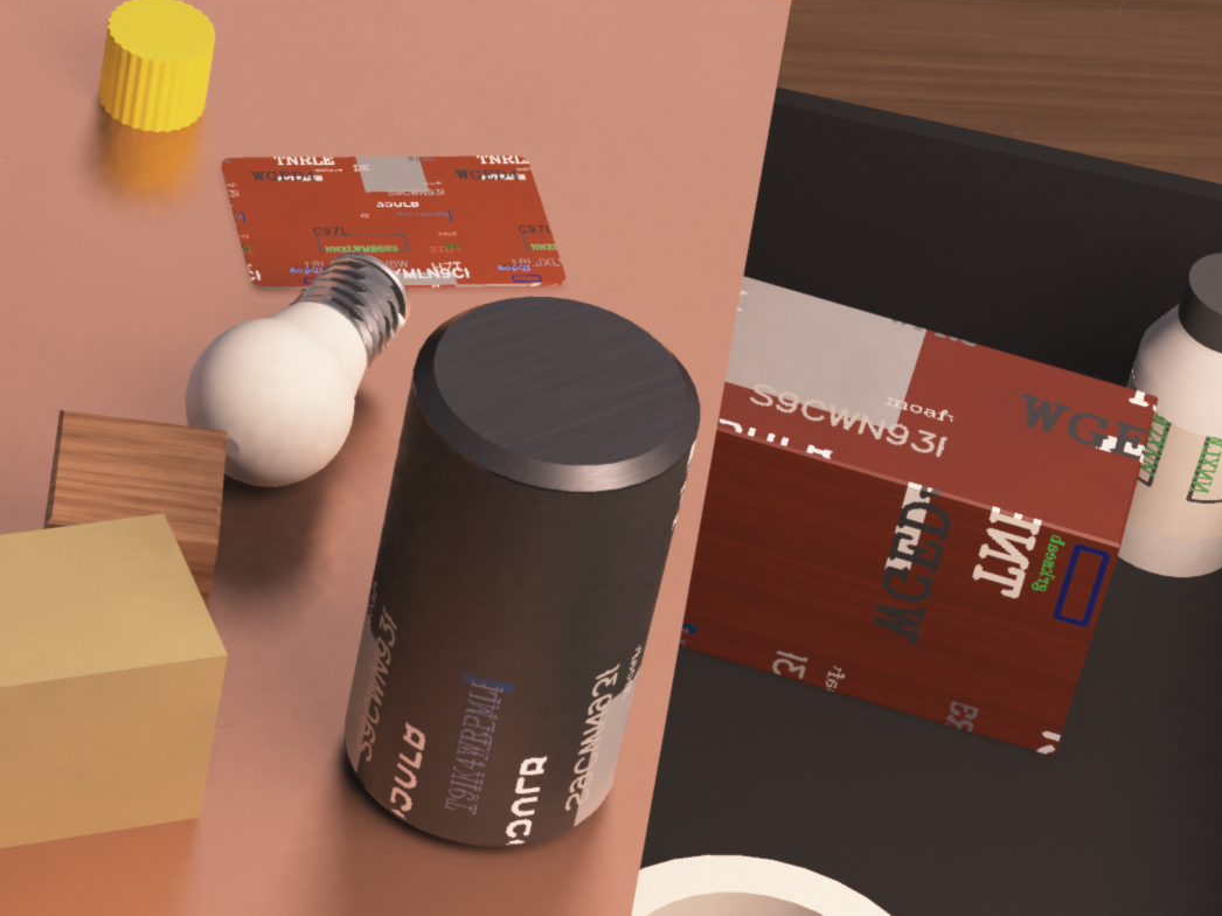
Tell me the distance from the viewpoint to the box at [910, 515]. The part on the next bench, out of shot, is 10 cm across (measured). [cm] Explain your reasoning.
Physical size: about 11.2 cm
Edges: (710, 461), (1110, 578)
Apparent size = sqrt((1110 - 710)^2 + (578 - 461)^2) = 417 px
Focal length: about 5240 px
Depth = focal length * physical size / apparent size = 5240 * 11.2 / 417 = 140.7 cm
